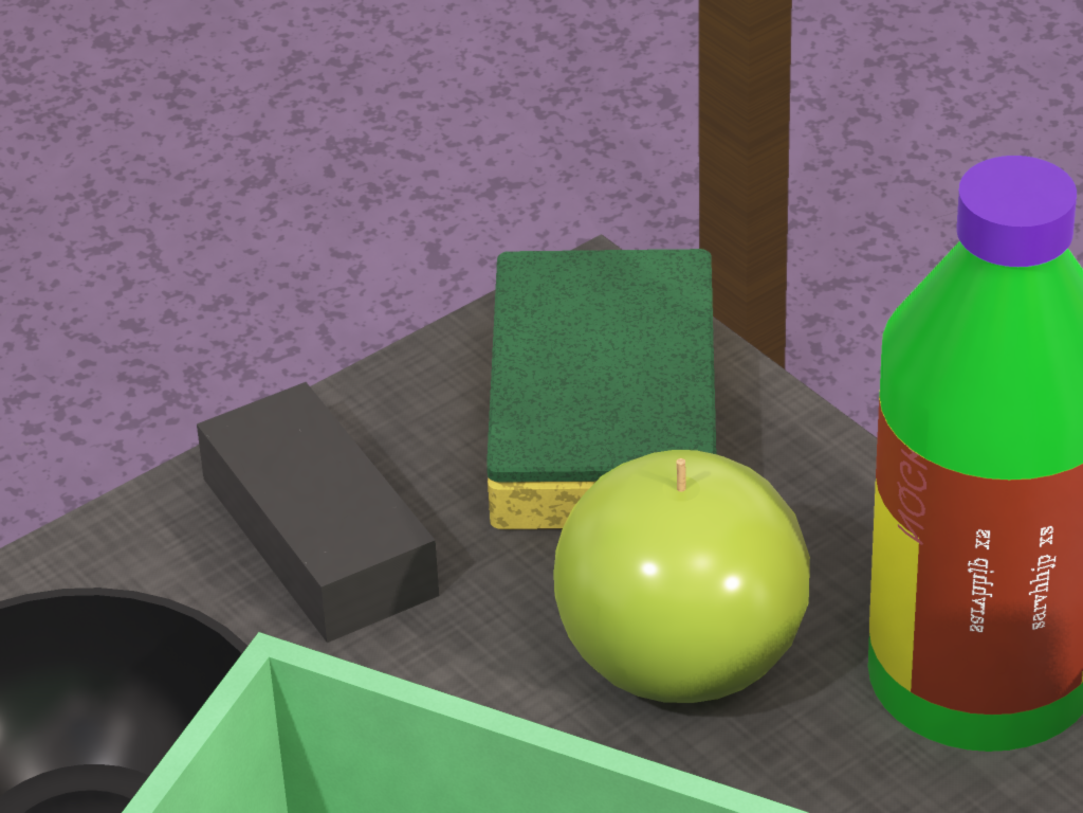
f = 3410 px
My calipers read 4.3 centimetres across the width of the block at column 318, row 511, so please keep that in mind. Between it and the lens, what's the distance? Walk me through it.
Real size = 4.3 cm (as stated)
Edge pixels: (260, 553), (375, 466)
Size in pixels = √((375 - 260)² + (553 - 466)²) = 144 px
Distance = focal length · real size / size in pixels = 3410 · 4.3 / 144 = 101.8 cm
